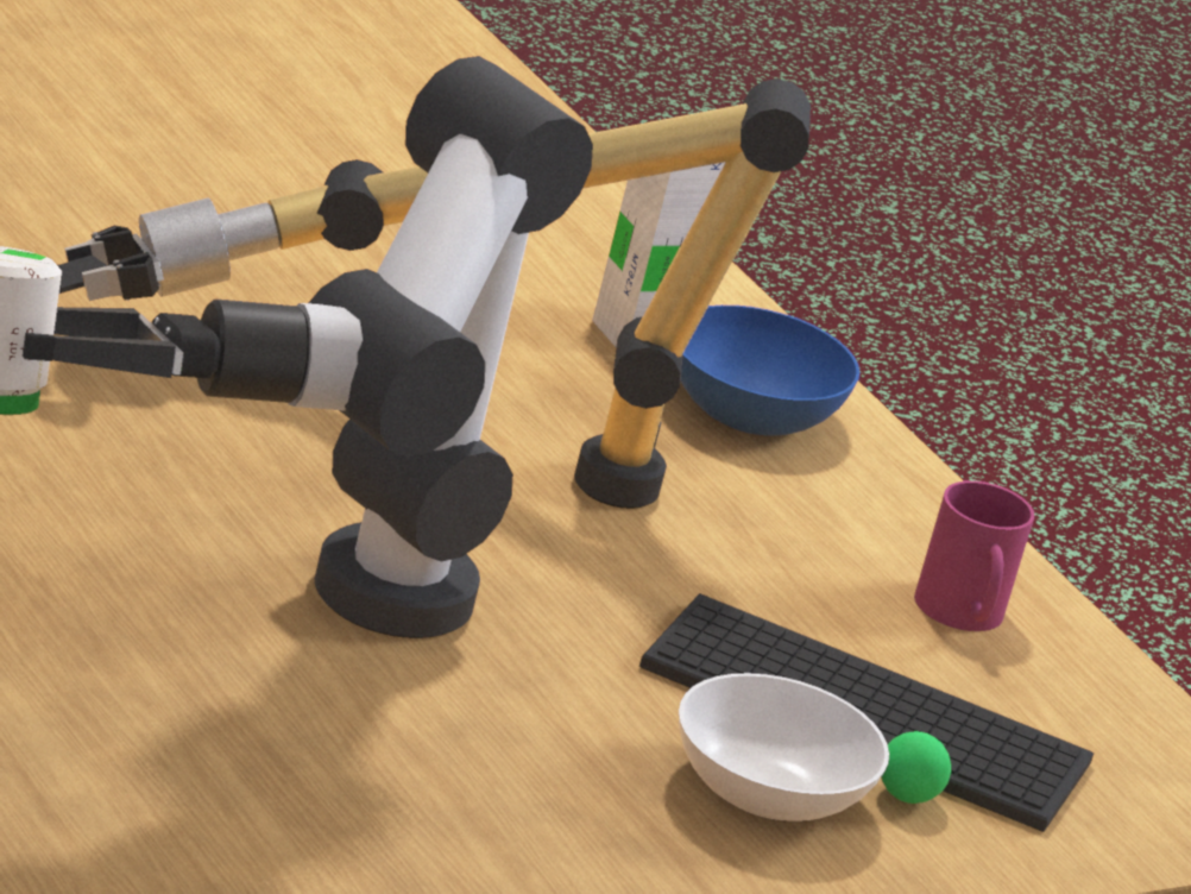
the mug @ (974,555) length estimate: 0.13 metres.
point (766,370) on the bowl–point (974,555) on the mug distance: 0.41 metres.
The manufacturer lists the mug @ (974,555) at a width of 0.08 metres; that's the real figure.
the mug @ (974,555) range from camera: 4.26 metres.
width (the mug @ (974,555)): 0.08 metres.
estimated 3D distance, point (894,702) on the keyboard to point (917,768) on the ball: 0.15 metres.
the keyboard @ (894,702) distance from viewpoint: 4.12 metres.
